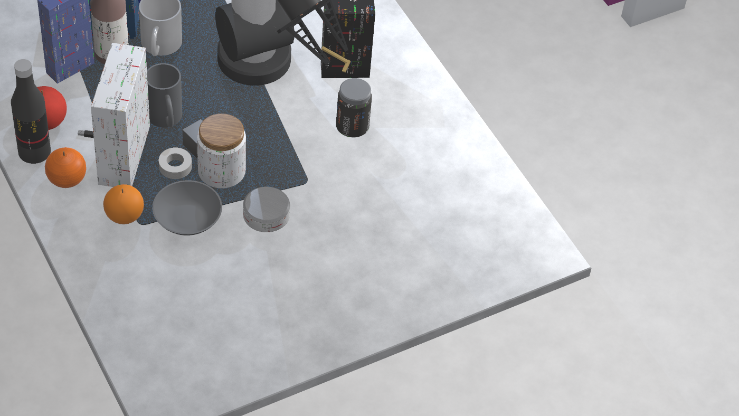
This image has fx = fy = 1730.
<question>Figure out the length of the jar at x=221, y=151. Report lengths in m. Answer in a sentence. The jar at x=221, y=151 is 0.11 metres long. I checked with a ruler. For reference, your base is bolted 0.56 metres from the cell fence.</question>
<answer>Along its longest axis, the jar at x=221, y=151 measures 0.11 metres.</answer>
